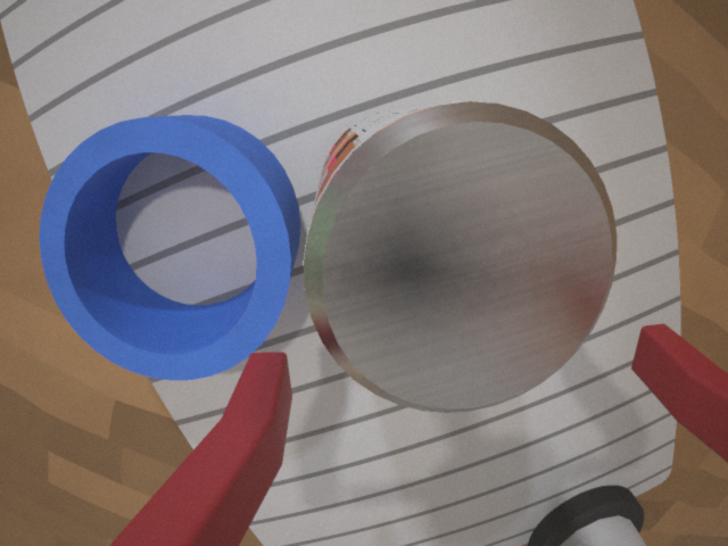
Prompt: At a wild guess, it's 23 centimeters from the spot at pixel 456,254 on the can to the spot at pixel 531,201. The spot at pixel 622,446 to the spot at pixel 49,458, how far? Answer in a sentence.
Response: Measured in 3D, the distance from the spot at pixel 622,446 to the spot at pixel 49,458 is 37.7 centimeters.

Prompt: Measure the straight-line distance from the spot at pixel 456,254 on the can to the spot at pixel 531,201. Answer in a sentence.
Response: Between the spot at pixel 456,254 on the can and the spot at pixel 531,201, the distance is 1.9 centimeters.

